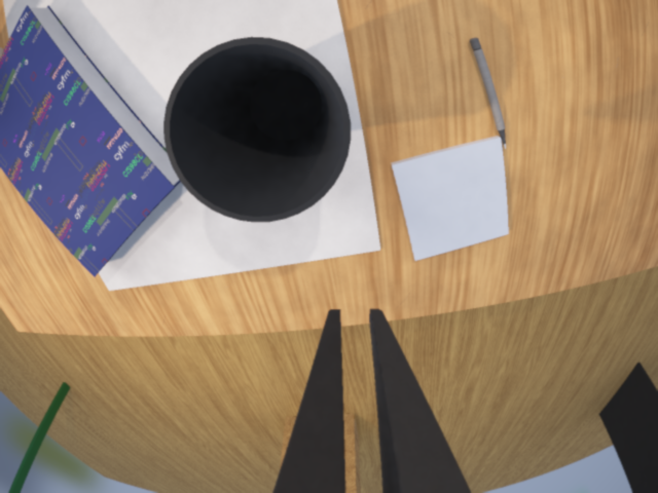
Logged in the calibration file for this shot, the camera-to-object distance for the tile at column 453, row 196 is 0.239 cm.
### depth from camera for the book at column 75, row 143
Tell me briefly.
Roughly 0.19 m from the viewpoint.

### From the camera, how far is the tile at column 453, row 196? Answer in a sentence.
I think there's been a mix-up: it looks like 0.239 m, not 0.239 cm.

